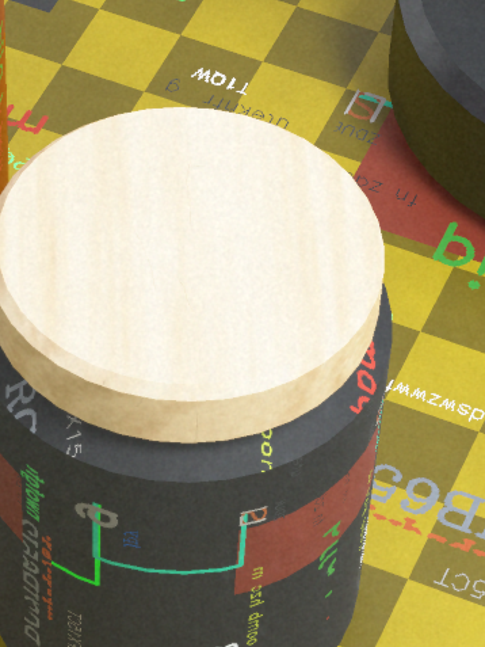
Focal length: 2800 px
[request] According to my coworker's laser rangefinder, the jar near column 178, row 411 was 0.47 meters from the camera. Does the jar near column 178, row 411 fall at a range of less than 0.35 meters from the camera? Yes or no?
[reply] No
